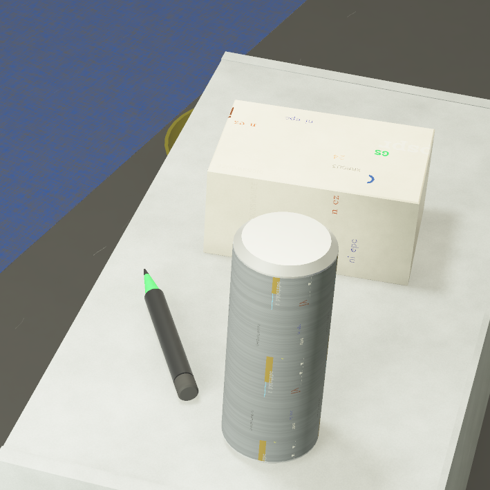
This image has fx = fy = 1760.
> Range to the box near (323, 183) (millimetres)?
Approx. 1045mm.
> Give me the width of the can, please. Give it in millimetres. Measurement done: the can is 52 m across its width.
That 52 m doesn't fit this picture. I'd estimate 52mm.
